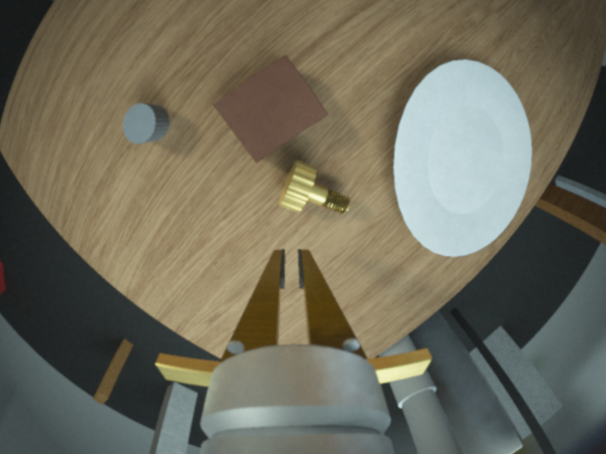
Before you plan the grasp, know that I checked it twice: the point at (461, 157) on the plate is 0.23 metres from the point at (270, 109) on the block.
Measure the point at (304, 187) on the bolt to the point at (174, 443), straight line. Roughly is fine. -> 2.72 metres
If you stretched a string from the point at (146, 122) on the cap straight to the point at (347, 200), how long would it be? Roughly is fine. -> 0.21 metres
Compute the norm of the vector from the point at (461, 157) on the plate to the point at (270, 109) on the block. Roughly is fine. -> 0.23 metres
